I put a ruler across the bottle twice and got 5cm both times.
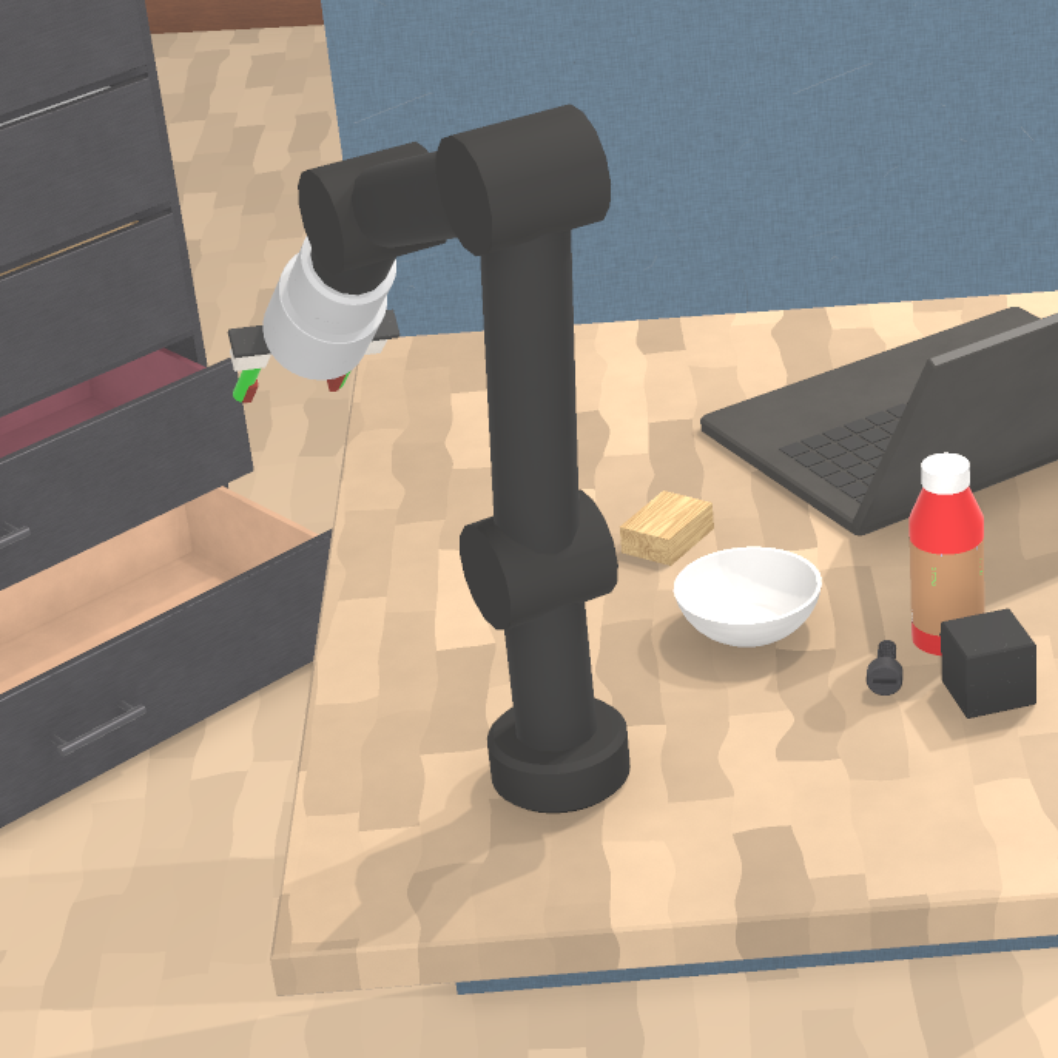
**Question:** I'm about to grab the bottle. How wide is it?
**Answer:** 5cm

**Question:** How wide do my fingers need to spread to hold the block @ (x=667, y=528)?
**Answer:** 7cm

